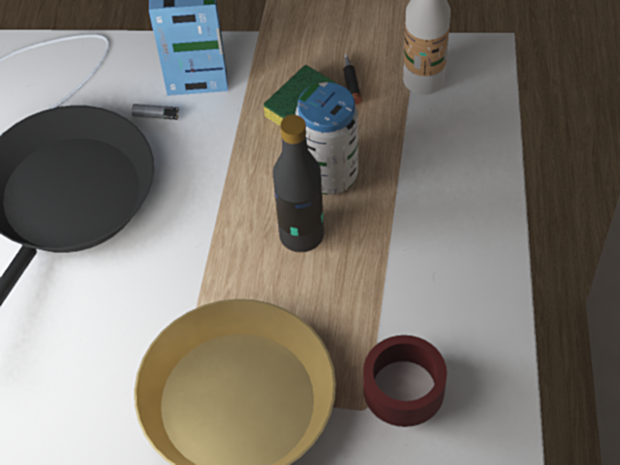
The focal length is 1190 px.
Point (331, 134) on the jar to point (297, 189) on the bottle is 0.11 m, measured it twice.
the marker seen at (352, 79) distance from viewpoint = 1.87 m
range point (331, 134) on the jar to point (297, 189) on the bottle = 0.11 m
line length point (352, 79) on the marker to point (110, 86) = 0.39 m
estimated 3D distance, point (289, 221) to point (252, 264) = 0.1 m
